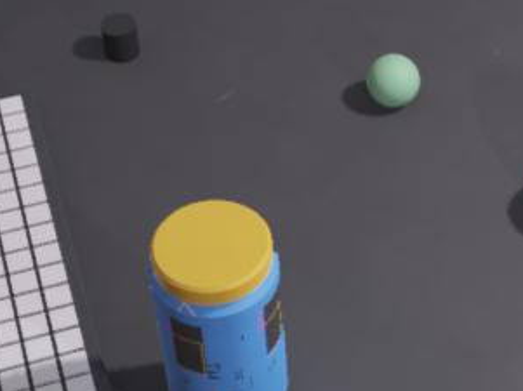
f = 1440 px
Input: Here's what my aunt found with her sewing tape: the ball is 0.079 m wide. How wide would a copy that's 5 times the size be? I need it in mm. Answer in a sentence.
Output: That would be 395 mm.
